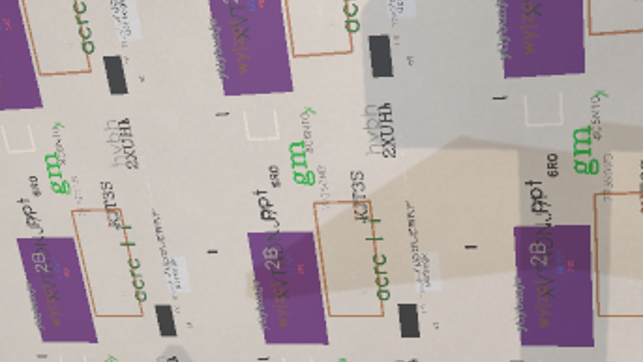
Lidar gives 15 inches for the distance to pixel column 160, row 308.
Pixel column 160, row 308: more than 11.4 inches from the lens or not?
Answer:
Yes
